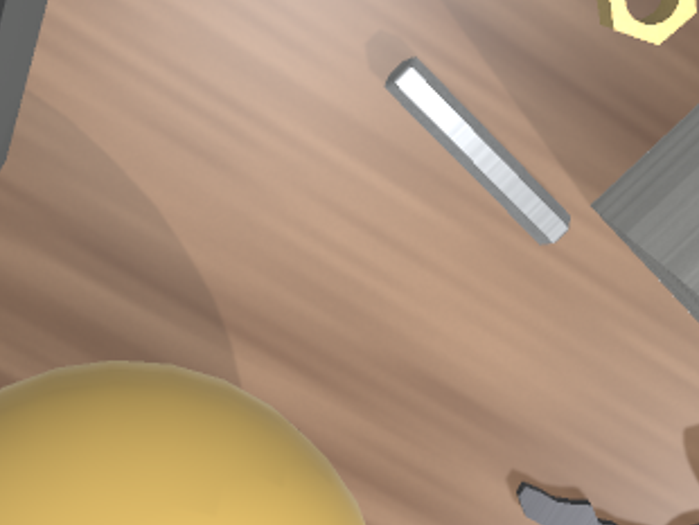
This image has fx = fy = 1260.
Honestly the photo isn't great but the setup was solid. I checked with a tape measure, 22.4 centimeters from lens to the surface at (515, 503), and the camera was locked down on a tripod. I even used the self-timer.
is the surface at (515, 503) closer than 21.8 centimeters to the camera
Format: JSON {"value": false}
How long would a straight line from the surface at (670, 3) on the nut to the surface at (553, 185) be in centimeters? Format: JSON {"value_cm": 3.5}
